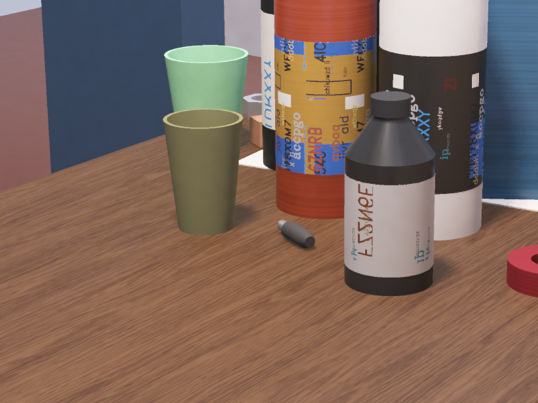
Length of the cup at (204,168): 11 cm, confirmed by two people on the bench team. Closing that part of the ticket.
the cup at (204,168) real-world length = 11 cm
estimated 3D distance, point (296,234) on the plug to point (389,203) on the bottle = 14.4 cm
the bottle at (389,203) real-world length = 15.2 cm
